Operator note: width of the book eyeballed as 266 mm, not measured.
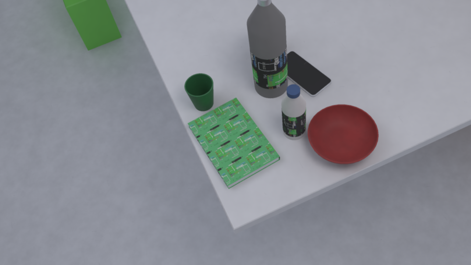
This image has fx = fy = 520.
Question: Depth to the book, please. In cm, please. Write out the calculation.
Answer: Actual size ≈ 14.3 cm
Opposite edges: (208, 157), (257, 126)
Size in the image = √((257 − 208)² + (157 − 126)²) = 58 px
Distance = focal length × actual size ÷ size in the image = 520 × 14.3 ÷ 58 = 128.2 cm
